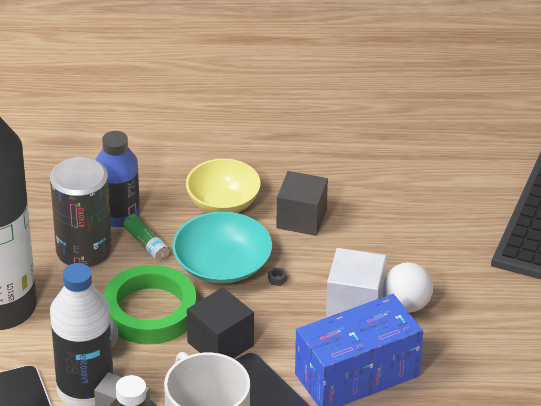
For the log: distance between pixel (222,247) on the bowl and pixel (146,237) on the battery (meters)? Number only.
0.09
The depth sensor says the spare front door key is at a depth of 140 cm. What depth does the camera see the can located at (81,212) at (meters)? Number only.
2.45
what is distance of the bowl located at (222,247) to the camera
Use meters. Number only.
2.54
